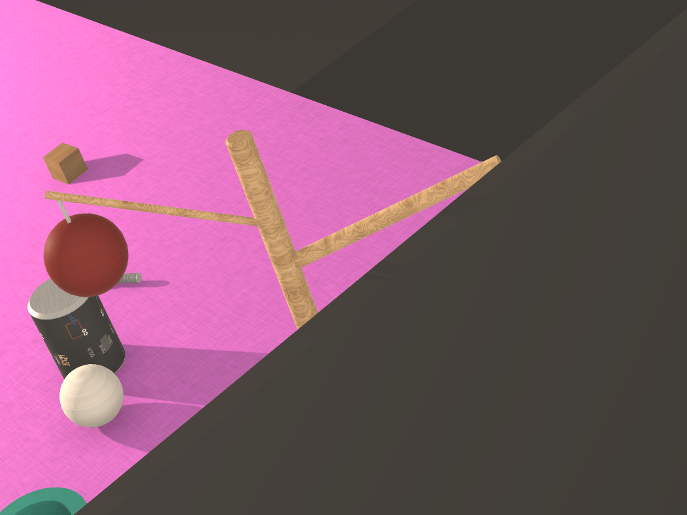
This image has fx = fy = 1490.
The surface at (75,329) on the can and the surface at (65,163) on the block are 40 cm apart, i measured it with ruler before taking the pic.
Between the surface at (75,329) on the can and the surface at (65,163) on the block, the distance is 40 cm.
